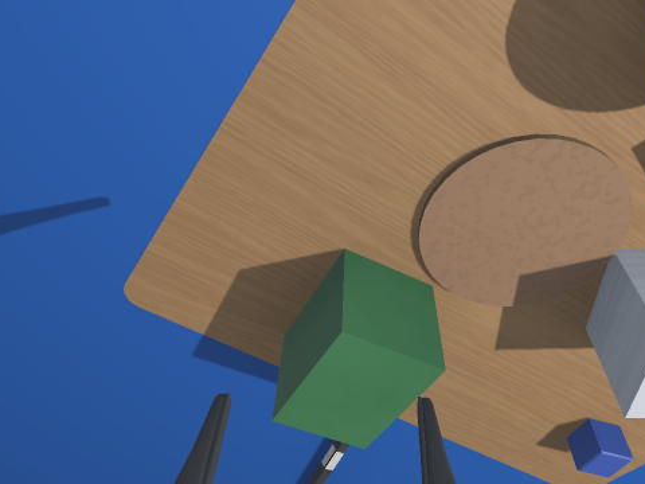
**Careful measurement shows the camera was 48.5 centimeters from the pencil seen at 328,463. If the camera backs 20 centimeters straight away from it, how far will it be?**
68.5 centimeters

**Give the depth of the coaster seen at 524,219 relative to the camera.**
31.9 centimeters

